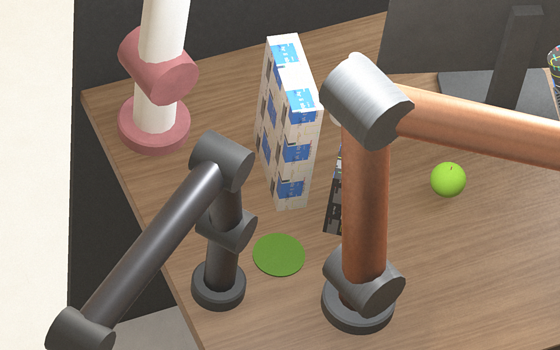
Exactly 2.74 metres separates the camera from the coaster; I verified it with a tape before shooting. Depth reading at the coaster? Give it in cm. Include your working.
Depth: about 274.0 cm (your figure)
So the depth is 274.0 cm.
